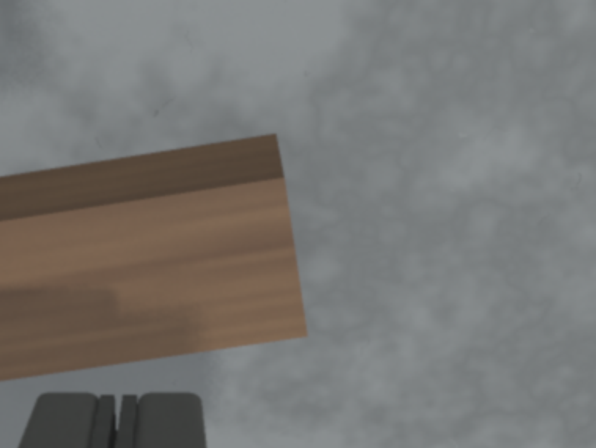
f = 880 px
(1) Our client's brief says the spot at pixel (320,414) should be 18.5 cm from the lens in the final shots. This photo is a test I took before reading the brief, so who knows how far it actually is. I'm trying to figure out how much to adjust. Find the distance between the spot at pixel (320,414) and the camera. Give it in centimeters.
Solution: 17.2 cm
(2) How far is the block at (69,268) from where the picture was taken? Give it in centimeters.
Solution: 13.2 cm
